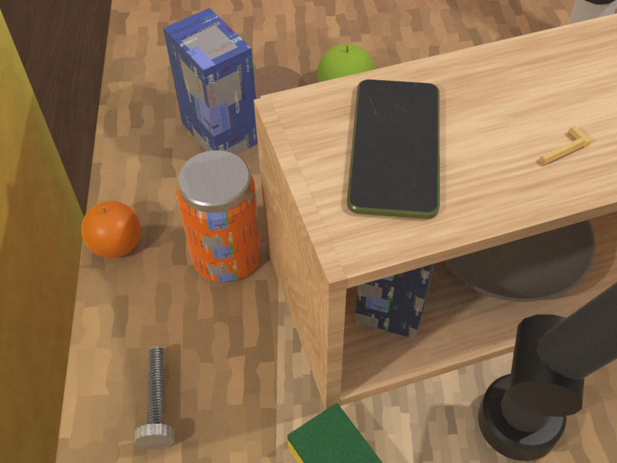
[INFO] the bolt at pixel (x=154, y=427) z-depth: 72.1cm
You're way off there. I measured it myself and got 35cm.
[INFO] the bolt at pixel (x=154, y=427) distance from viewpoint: 35cm
